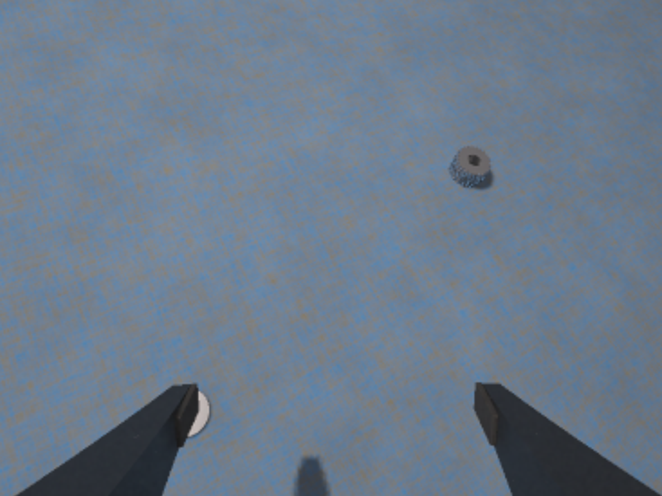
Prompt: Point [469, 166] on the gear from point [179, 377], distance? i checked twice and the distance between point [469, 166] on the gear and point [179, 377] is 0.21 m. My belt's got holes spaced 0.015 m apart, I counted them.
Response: Measured point to point, point [469, 166] on the gear and point [179, 377] are 0.21 m apart.

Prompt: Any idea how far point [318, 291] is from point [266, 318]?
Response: In the real scene, point [318, 291] and point [266, 318] are separated by 0.032 m, point to point.

